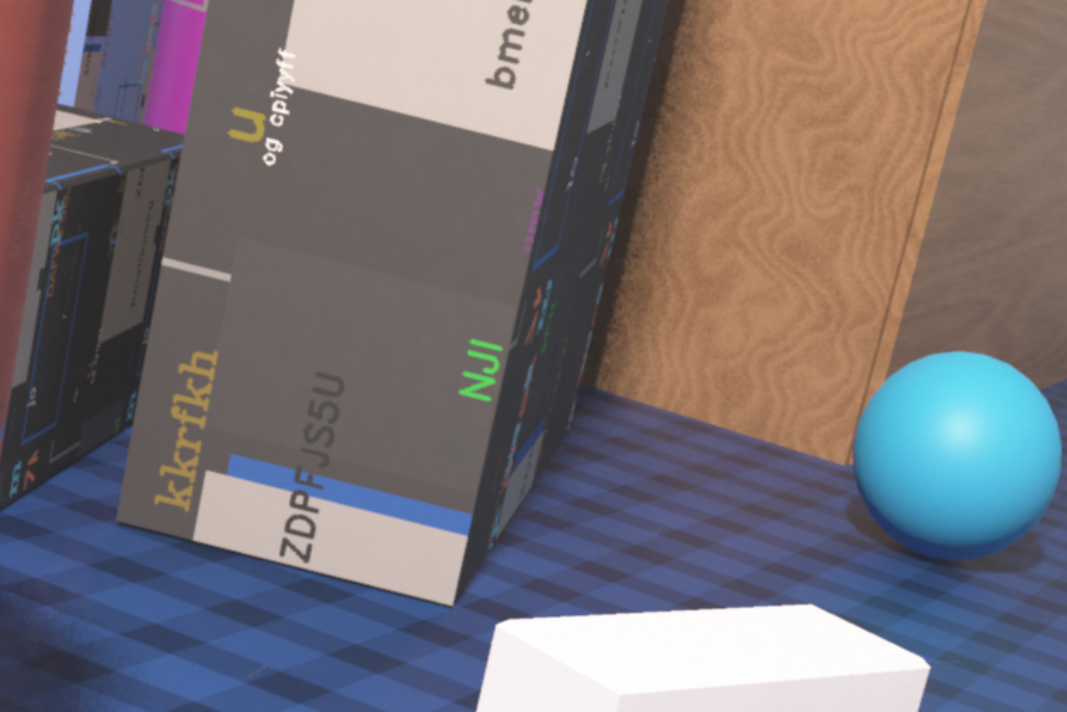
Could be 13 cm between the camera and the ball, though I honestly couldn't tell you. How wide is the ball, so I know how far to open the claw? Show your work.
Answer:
Distance from the camera ≈ 50.0 cm
Endpoints: (883, 529), (1030, 382)
Apparent size = √((1030 - 883)² + (529 - 382)²) = 208 px
Focal length ≈ 2310 px
Physical size = distance from the camera · apparent size / focal length = 50.0 · 208 / 2310 = 4.5 cm
